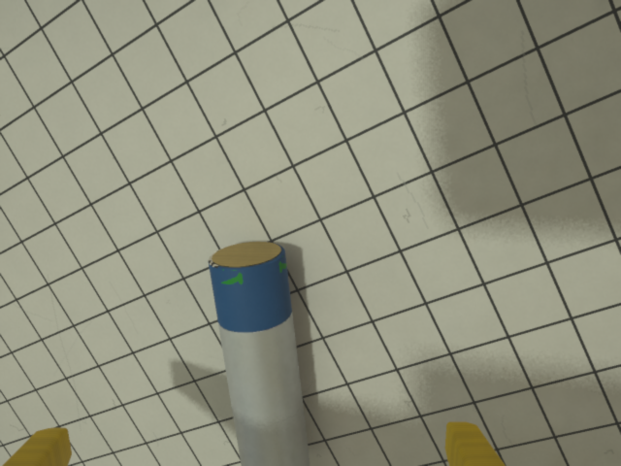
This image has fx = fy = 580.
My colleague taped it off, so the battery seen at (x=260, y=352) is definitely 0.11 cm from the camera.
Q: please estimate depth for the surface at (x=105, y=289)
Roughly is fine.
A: approximately 0.13 m
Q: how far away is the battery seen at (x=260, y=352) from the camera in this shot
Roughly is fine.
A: I think there's been a mix-up: it looks like 0.11 m, not 0.11 cm.
